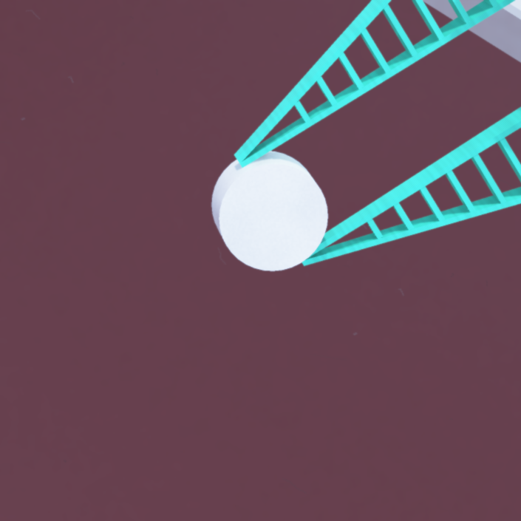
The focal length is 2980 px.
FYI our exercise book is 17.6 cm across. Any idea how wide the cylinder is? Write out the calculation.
Depth ~ 87.9 cm
Edges: (221, 235), (318, 186)
Span in pixels = sqrt((318 - 221)**2 + (235 - 186)**2) = 109 px
Physical span = depth * span in pixels / focal length = 87.9 * 109 / 2980 = 3.2 cm
